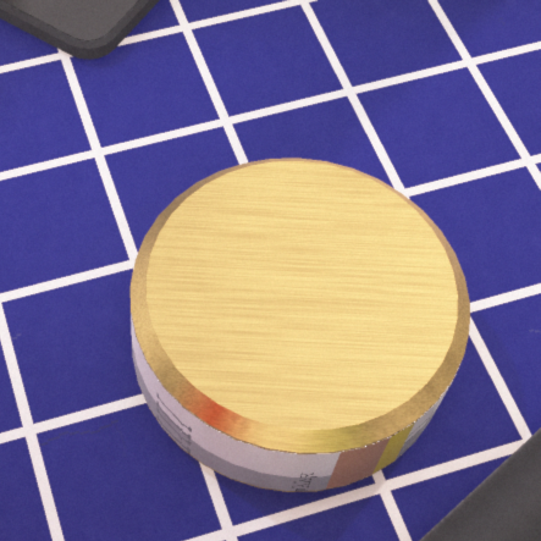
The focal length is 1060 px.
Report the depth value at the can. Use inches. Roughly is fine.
roughly 10 inches
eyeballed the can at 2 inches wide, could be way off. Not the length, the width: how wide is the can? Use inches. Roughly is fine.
roughly 3 inches
